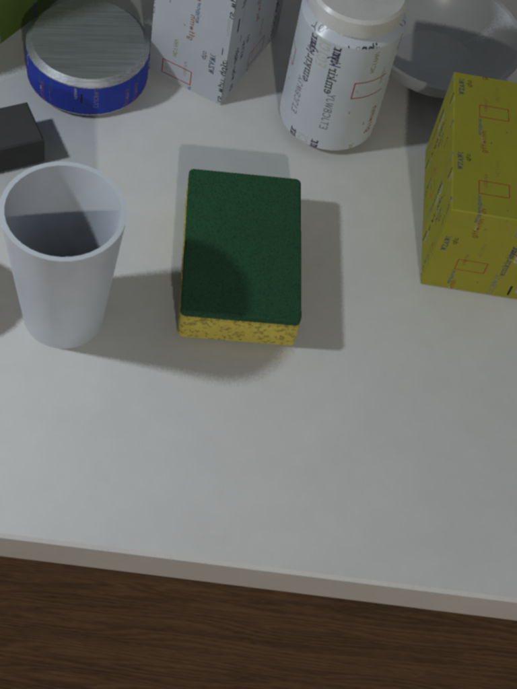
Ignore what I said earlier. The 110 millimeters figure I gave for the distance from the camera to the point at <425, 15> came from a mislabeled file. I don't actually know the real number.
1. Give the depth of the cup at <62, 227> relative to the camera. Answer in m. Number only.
0.742
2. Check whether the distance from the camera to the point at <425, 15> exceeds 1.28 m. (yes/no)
No.
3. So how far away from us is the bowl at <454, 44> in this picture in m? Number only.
0.945
